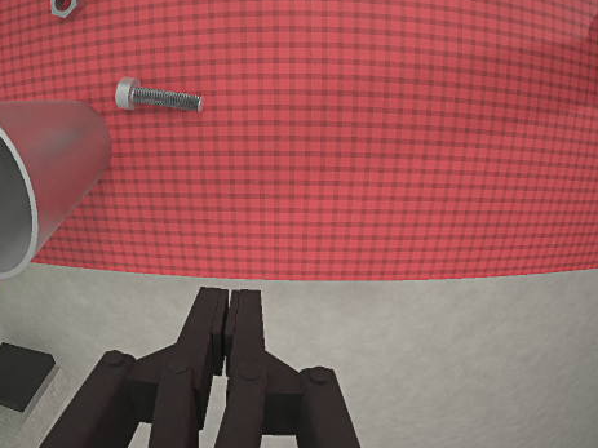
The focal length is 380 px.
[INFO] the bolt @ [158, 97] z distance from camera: 19 centimeters
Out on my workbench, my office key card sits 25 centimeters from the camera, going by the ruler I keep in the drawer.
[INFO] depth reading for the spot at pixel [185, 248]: 25 centimeters
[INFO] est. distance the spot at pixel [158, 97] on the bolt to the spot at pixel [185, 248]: 10 centimeters
